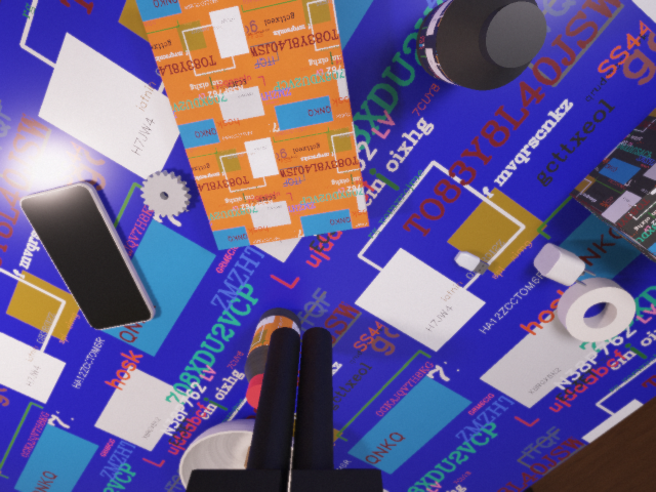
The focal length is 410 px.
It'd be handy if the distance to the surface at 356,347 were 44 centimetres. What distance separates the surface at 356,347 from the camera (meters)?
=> 0.462 m.
